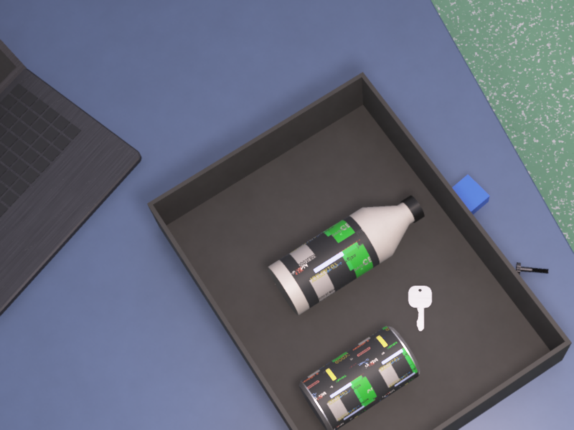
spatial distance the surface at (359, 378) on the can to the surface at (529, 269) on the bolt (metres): 0.25
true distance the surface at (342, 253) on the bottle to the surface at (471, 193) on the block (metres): 0.18
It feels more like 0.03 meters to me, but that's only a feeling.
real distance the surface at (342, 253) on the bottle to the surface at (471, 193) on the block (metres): 0.18
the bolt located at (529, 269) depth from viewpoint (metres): 1.33
